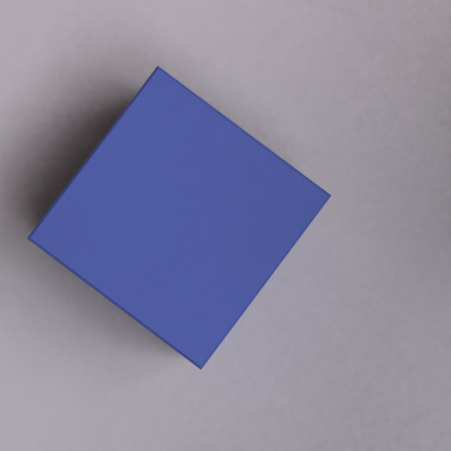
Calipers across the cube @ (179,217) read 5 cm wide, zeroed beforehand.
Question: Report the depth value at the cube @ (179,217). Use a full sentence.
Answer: The cube @ (179,217) has a depth from the camera of 29 cm.

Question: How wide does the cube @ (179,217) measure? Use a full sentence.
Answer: The span of the cube @ (179,217) from edge to edge is 5 cm.

